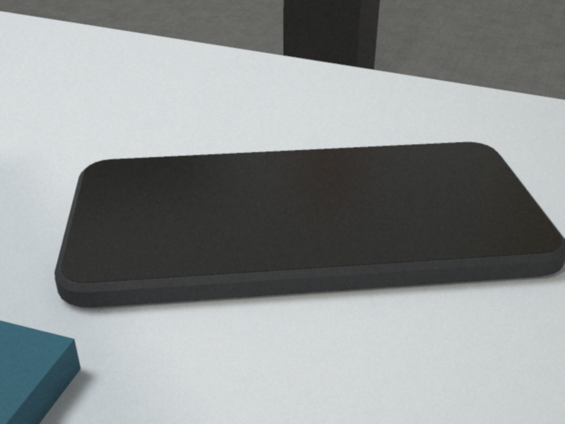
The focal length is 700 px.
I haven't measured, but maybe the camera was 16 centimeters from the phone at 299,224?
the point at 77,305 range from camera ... 18.3 centimeters.
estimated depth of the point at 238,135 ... 26.7 centimeters.
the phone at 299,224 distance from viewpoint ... 20.3 centimeters.
